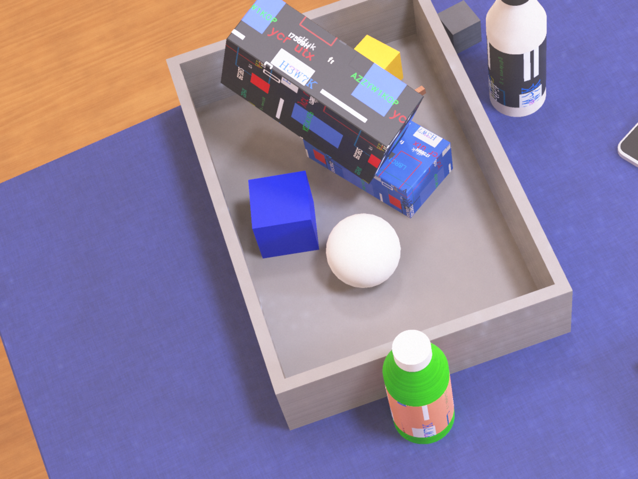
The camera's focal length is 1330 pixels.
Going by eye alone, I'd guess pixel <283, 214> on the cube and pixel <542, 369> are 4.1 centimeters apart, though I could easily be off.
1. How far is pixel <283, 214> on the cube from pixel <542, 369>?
26.7 centimeters
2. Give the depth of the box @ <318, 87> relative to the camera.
113.4 centimeters
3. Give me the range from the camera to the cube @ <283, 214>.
120.1 centimeters
